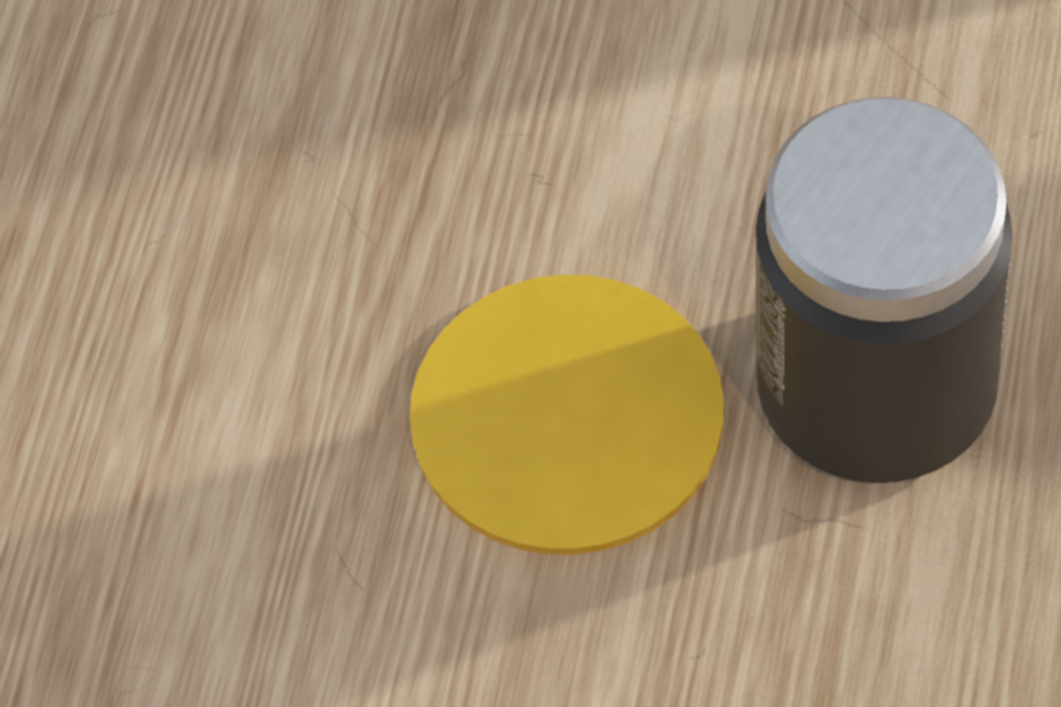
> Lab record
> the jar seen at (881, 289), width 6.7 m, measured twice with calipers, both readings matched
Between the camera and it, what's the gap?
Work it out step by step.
6.7 m can't be right, so I'll go by the picture.
Real span: about 6.7 cm
Edges: (756, 289), (1007, 289)
Apparent span = 1007 - 756 = 251 px
Focal length: about 4120 px
Distance from the camera = focal length * real span / apparent span = 4120 * 6.7 / 251 = 110.0 cm
